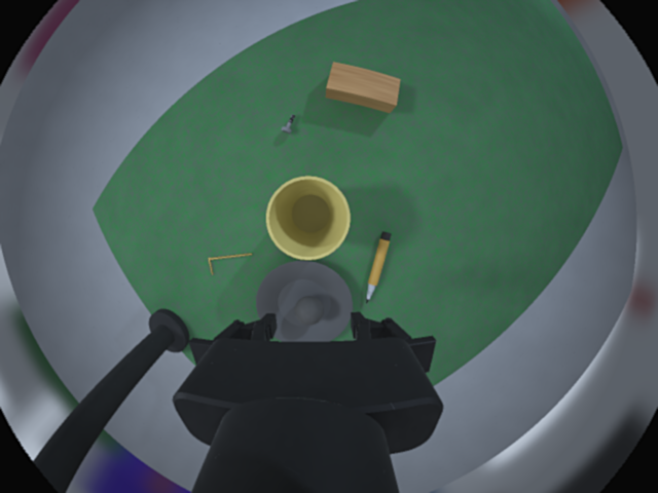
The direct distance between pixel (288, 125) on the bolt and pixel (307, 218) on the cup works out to 13.5 centimeters.
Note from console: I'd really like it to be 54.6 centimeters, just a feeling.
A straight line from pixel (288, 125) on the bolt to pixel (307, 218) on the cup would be 13.5 centimeters long.
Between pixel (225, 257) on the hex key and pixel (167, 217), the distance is 12.7 centimeters.
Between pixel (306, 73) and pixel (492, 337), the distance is 62.3 centimeters.
